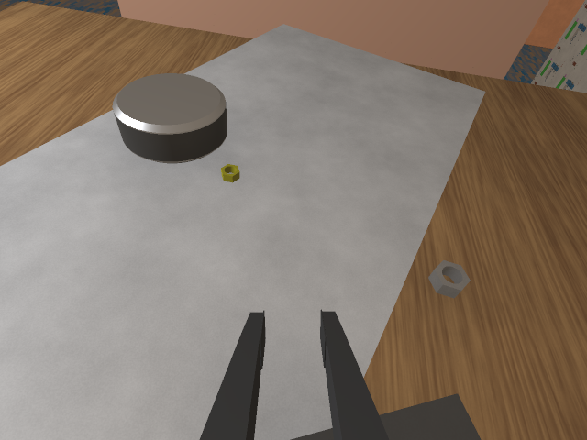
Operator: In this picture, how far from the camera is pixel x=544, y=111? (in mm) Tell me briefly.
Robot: In camera coordinates, pixel x=544, y=111 has a depth of 389mm.
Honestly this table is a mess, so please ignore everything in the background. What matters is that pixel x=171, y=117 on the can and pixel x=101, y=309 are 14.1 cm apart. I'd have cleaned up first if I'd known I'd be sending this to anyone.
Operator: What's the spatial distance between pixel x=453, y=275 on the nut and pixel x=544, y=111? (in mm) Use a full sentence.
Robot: Measured in 3D, the distance from pixel x=453, y=275 on the nut to pixel x=544, y=111 is 303mm.
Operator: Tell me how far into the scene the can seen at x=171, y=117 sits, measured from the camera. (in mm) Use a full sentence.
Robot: The z-distance from the camera to the can seen at x=171, y=117 is 251mm.
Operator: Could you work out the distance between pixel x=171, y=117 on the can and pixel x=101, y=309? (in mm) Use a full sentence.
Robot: The distance from pixel x=171, y=117 on the can to pixel x=101, y=309 is 141mm.
